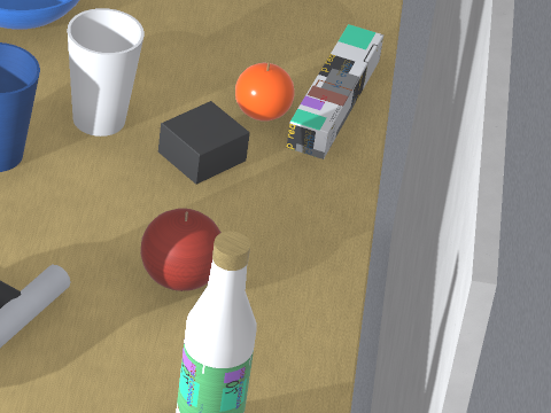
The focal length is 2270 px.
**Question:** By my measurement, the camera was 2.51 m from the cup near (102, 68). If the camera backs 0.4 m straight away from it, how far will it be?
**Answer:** 2.91 m.

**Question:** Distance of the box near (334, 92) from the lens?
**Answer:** About 2.63 m.

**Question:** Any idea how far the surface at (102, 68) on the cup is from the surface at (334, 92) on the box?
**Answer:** About 0.29 m.

